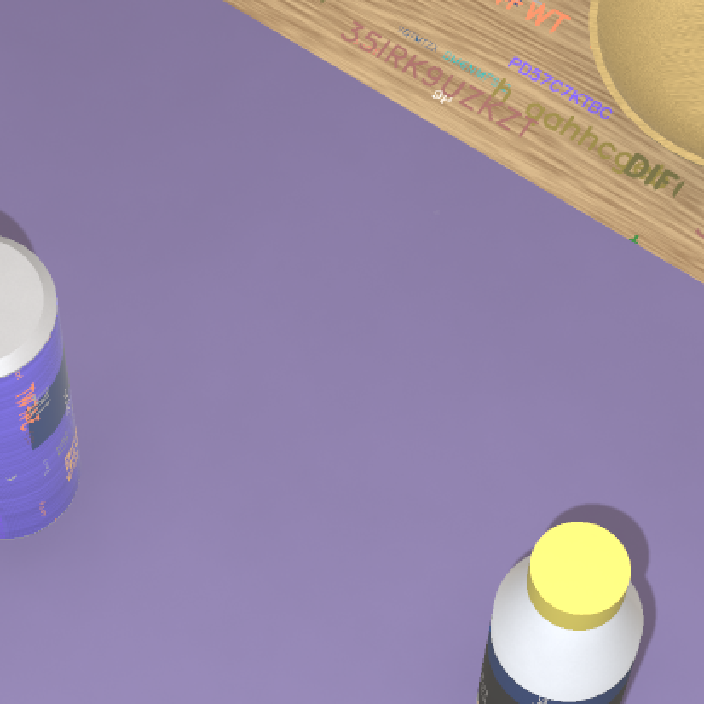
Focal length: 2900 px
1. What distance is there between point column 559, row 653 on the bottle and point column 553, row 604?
2.7 centimeters
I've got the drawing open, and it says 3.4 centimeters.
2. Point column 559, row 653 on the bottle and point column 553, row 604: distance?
3.4 centimeters
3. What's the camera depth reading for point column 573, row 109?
136.7 centimeters
